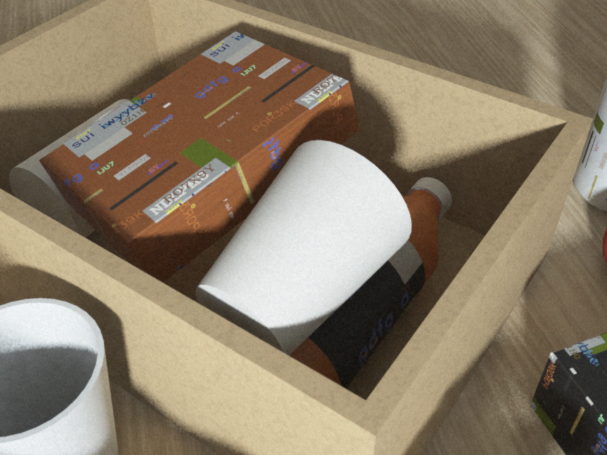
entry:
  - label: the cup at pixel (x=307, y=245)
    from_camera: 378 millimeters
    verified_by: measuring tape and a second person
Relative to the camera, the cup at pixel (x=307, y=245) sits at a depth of 378 millimeters.
